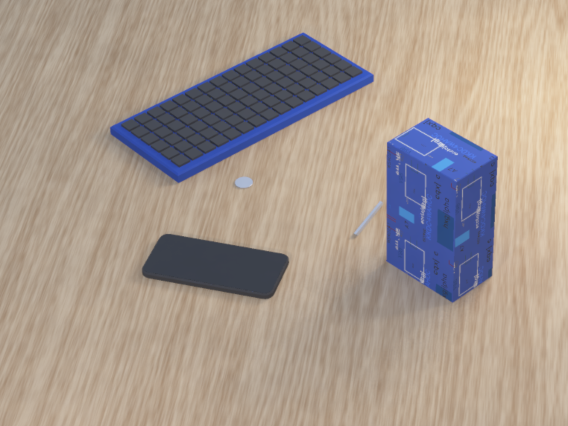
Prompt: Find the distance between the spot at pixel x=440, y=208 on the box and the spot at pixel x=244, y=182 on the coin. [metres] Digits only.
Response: 0.31

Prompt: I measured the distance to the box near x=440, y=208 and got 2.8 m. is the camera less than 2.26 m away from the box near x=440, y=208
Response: No

